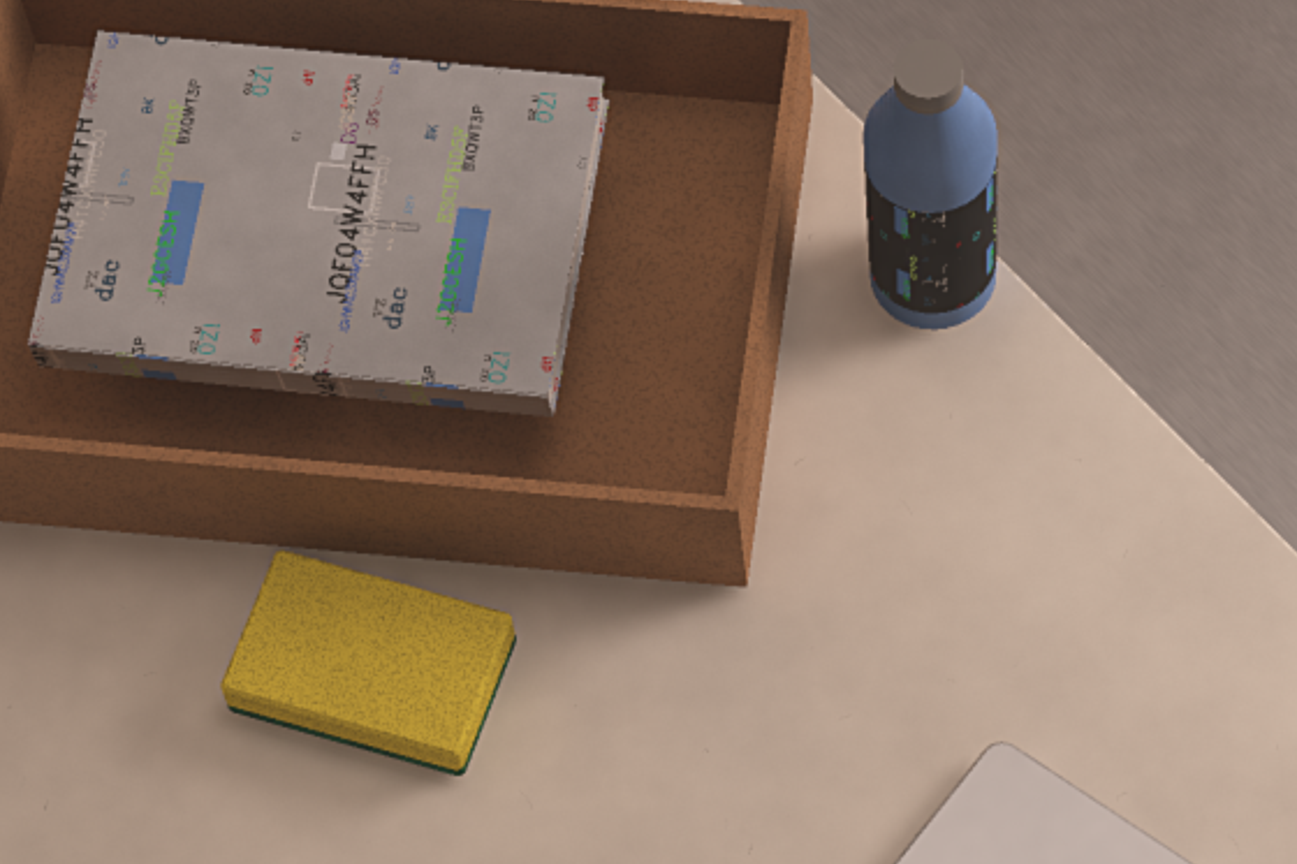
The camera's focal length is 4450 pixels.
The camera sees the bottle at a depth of 6.4 feet.
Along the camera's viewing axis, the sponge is 6.5 feet out.
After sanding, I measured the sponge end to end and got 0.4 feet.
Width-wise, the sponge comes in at 0.3 feet.
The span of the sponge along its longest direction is 0.4 feet.
